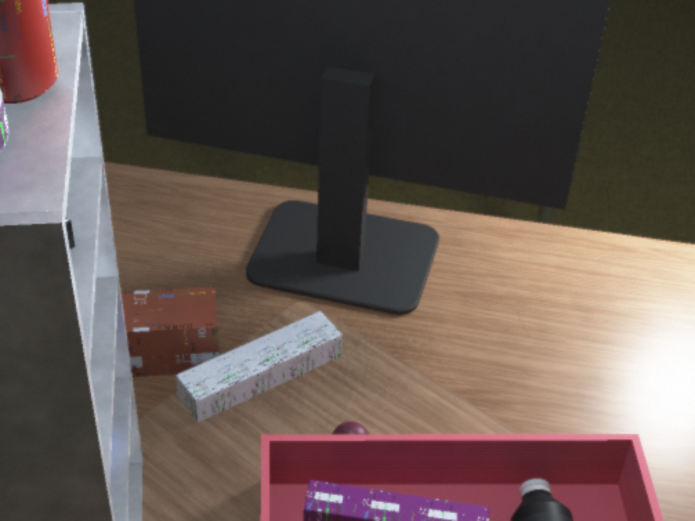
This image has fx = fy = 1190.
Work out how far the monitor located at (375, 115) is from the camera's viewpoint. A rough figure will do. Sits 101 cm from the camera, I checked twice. 101 cm from the camera.
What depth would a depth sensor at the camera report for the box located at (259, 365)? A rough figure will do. It's 100 cm away.
